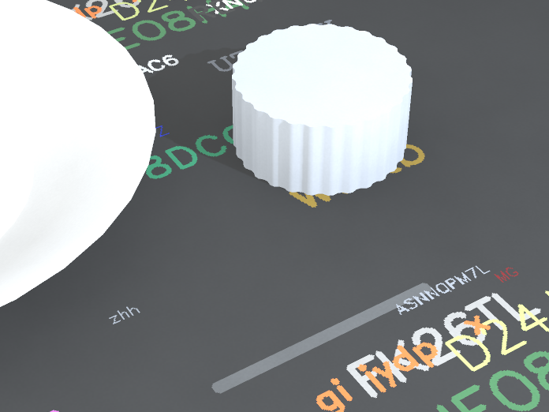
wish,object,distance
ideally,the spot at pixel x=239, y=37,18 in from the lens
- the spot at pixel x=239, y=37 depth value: 17.7 in
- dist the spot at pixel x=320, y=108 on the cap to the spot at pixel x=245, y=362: 3.4 in
